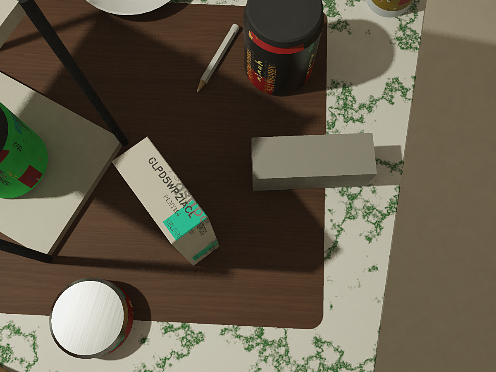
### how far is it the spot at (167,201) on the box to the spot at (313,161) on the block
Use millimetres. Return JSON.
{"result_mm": 202}

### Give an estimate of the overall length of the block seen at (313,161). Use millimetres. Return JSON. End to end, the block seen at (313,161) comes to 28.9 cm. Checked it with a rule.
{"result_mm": 289}

